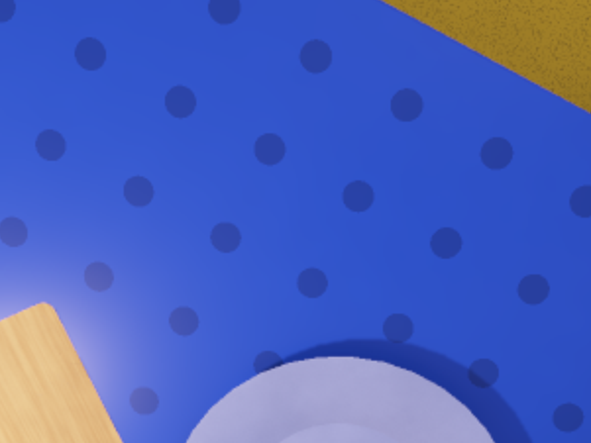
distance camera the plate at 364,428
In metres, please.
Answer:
0.38 m.
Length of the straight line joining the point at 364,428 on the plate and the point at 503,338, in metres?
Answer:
0.102 m.
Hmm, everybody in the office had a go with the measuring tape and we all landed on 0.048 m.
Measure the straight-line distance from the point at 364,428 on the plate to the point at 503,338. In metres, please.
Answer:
0.048 m.
